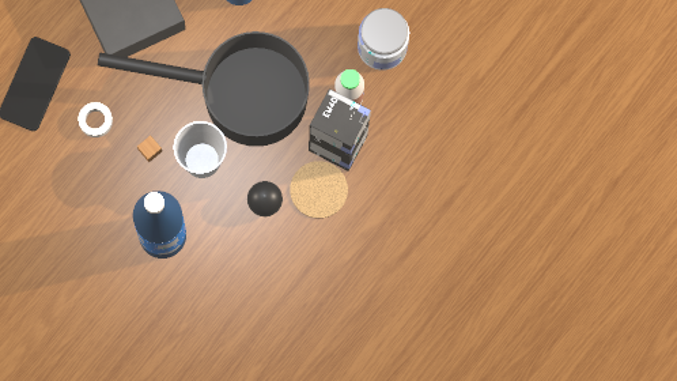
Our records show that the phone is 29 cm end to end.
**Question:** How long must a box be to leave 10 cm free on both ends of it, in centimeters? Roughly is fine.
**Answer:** 49

